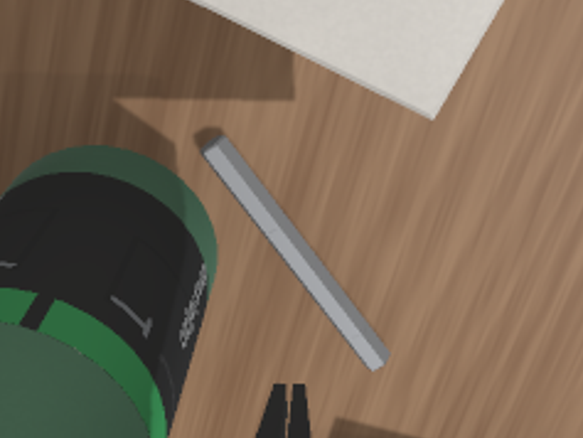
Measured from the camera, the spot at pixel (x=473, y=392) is 228 millimetres away.
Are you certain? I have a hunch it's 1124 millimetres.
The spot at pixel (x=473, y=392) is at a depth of 228 millimetres.
